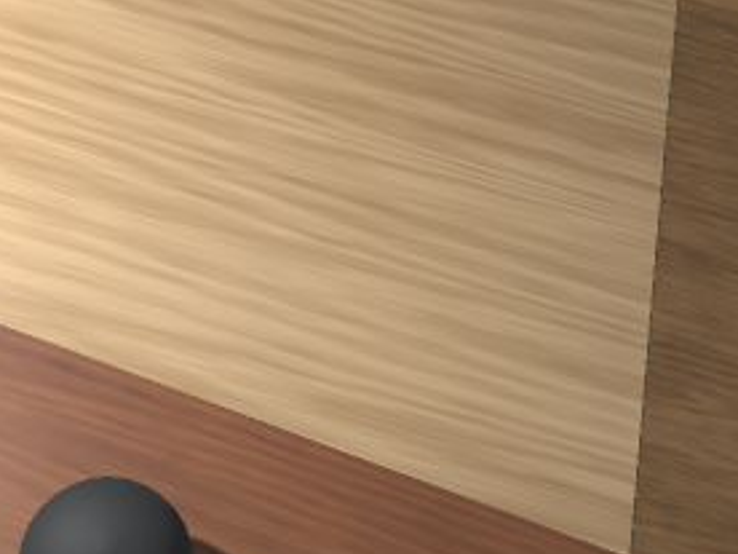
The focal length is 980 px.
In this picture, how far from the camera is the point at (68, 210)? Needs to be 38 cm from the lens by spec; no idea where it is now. about 45.7 cm
